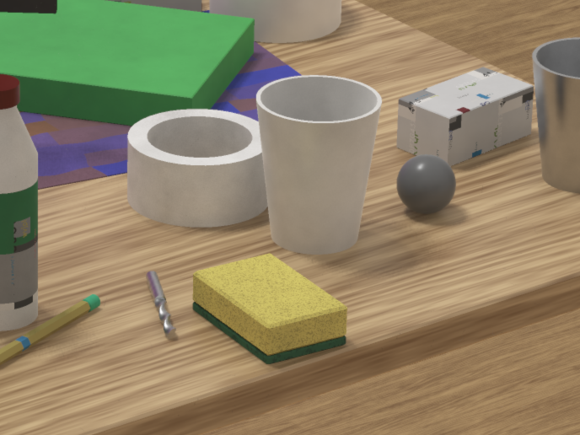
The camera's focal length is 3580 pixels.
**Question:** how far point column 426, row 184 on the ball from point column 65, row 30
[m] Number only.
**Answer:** 0.39

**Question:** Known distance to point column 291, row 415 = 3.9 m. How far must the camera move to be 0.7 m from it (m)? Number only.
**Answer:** 3.2

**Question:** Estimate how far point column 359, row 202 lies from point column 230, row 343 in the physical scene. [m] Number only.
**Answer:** 0.18

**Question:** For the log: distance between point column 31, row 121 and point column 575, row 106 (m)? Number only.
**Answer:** 0.42

